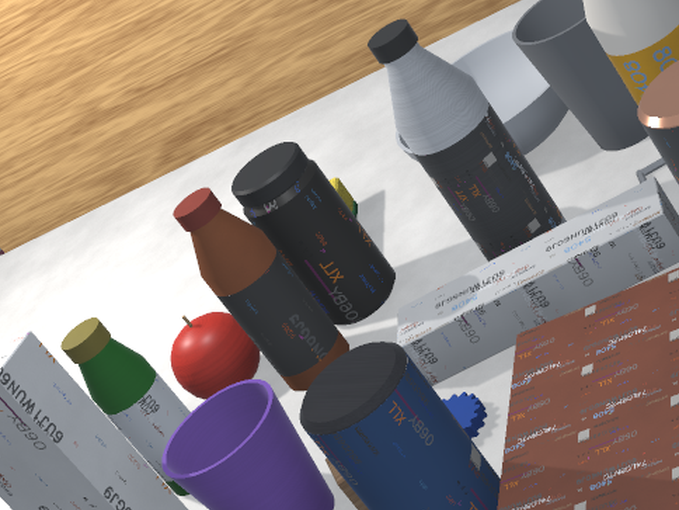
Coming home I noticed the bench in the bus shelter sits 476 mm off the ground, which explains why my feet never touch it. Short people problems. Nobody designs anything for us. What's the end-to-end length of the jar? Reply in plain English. Somewhere around 137 mm.
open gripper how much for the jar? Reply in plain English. That'd be about 56 mm.
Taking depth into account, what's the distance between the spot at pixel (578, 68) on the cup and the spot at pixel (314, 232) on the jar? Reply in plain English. Looks like 215 mm.
